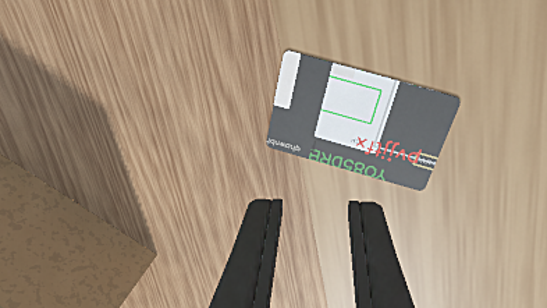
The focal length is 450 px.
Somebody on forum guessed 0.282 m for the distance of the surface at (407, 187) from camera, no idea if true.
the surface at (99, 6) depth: 0.225 m
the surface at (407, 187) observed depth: 0.227 m
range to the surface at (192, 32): 0.219 m
